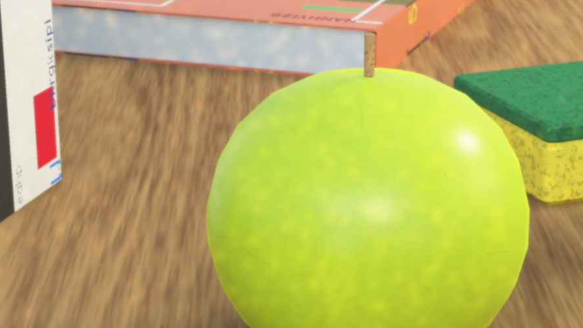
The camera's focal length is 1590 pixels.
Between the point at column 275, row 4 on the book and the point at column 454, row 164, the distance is 33 cm.
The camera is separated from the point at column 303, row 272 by 35 cm.
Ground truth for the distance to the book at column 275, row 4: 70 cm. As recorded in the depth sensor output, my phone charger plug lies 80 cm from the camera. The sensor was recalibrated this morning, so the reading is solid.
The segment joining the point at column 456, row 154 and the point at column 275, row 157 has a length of 4 cm.
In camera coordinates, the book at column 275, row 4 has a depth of 70 cm.
